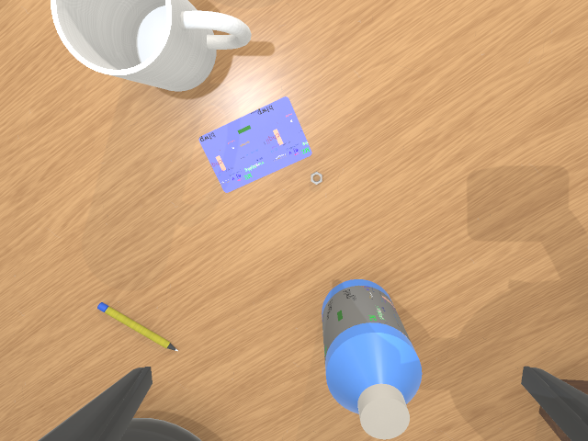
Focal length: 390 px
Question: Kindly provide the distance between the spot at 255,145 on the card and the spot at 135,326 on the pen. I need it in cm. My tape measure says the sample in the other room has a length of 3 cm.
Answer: ~21 cm

